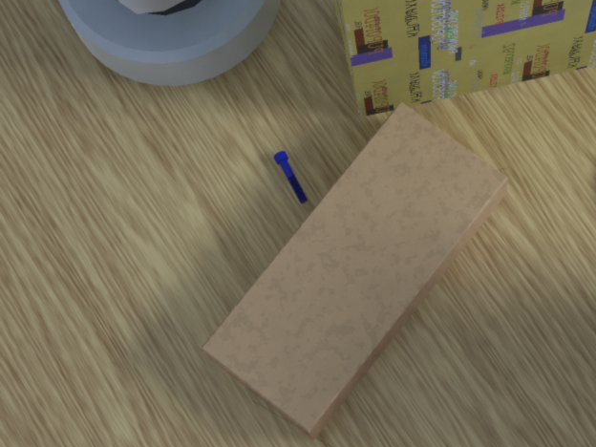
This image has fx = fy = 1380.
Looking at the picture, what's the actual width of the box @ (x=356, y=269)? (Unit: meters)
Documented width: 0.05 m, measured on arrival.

0.05 m.

